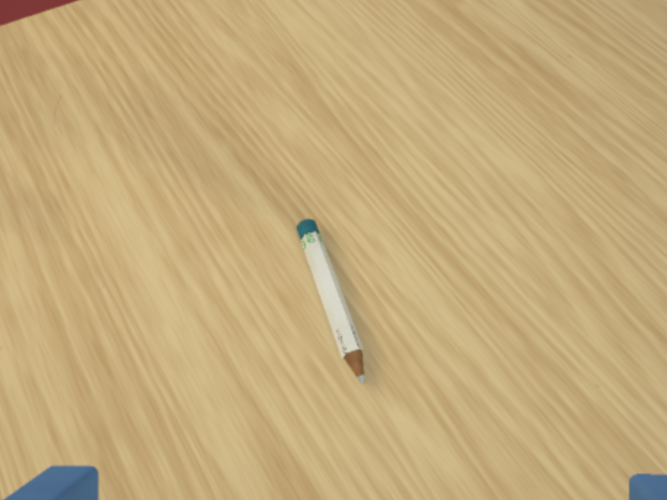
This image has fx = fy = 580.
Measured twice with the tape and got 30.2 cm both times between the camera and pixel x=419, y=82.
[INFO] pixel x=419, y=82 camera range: 30.2 cm
